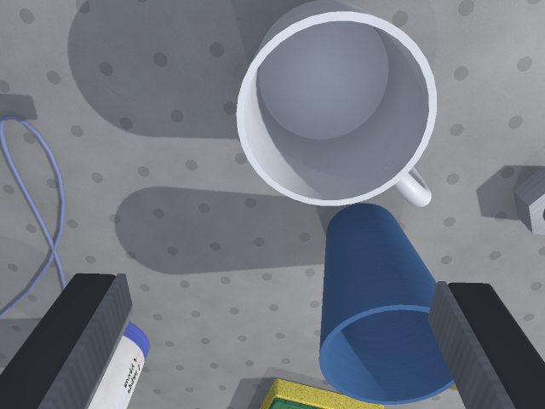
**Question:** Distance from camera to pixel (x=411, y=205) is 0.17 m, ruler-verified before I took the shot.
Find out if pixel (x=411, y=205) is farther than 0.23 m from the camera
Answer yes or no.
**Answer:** no

